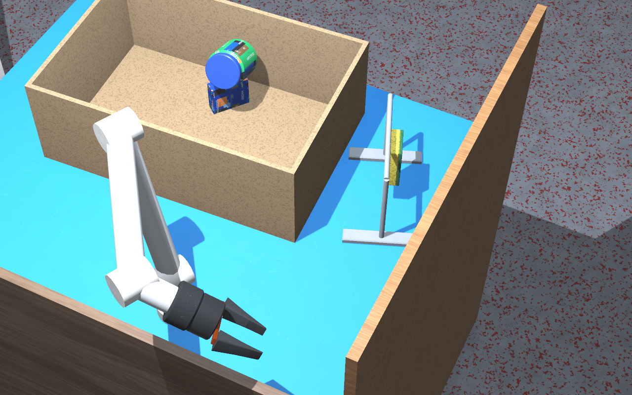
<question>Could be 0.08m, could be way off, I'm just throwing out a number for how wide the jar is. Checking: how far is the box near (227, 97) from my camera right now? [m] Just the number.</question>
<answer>2.46</answer>
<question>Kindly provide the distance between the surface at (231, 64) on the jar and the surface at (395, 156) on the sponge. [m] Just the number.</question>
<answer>0.42</answer>
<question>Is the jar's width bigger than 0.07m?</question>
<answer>Yes.</answer>
